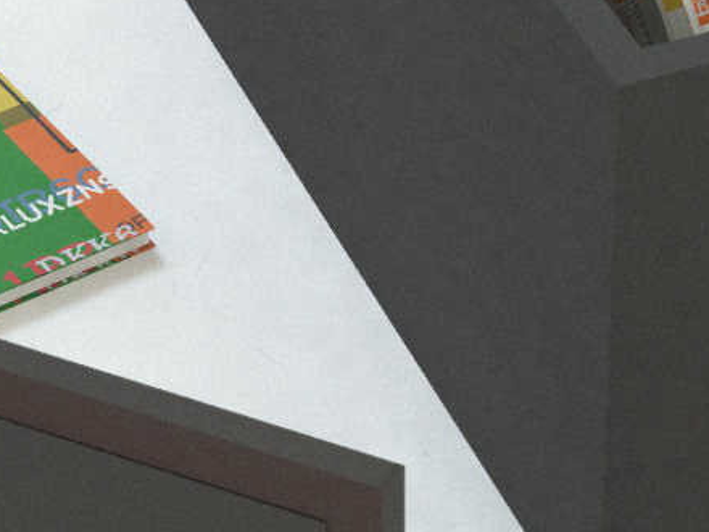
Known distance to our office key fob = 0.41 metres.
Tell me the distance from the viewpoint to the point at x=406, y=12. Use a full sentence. The point at x=406, y=12 has a depth from the camera of 1.27 metres.
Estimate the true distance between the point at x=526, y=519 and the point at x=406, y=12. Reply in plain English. Straight-line distance, the point at x=526, y=519 to the point at x=406, y=12: 0.17 metres.
